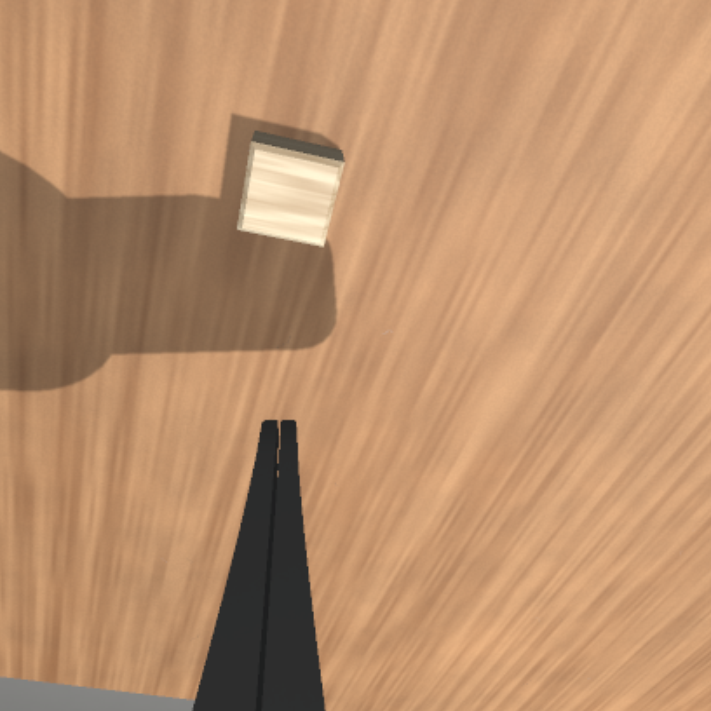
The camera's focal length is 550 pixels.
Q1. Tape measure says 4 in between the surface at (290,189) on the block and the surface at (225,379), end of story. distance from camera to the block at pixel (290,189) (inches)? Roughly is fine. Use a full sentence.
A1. The camera is separated from the block at pixel (290,189) by 7 in.

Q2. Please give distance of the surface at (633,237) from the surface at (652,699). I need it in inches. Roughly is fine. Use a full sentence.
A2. The vector from the surface at (633,237) to the surface at (652,699) has a length of 15 in.

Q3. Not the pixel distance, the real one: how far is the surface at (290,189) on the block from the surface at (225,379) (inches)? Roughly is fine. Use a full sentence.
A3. The direct distance between the surface at (290,189) on the block and the surface at (225,379) works out to 4 in.

